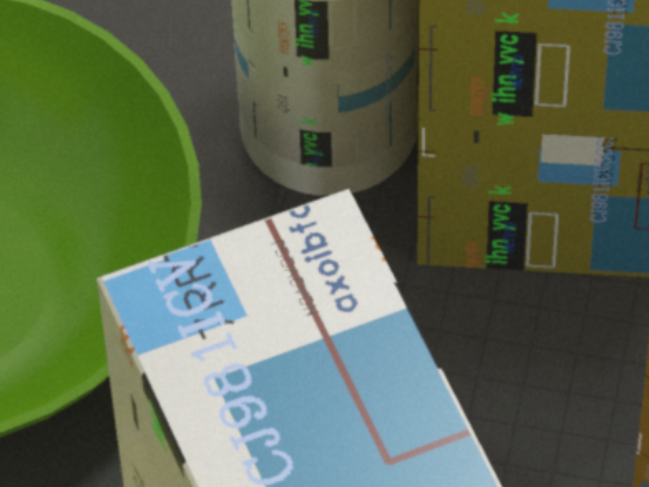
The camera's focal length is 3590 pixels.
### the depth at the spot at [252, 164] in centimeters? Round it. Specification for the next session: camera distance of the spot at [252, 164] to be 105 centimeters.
Looks like 109 centimeters.

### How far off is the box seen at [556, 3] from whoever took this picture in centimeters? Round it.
Close to 95 centimeters.

